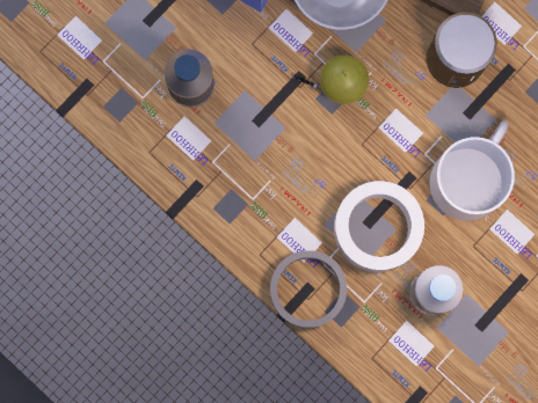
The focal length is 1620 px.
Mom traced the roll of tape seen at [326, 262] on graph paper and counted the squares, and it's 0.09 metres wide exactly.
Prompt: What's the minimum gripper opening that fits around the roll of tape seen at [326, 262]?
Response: 0.09 metres

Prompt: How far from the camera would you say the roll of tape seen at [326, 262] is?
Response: 1.94 metres

